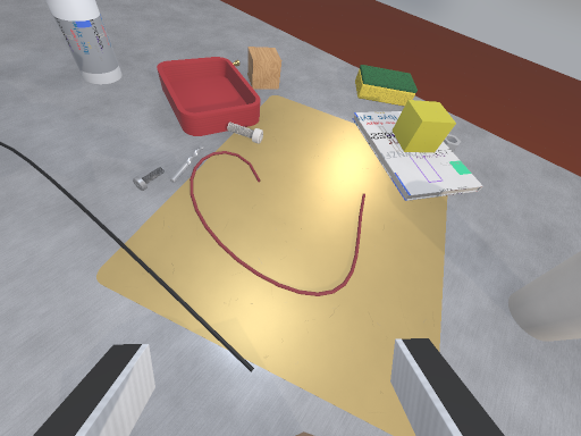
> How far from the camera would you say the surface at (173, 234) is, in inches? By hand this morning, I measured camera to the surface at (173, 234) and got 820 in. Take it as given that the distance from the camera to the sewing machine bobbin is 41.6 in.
820 in can't be right. It looks like about 10 in.
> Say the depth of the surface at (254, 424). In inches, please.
7.1 in
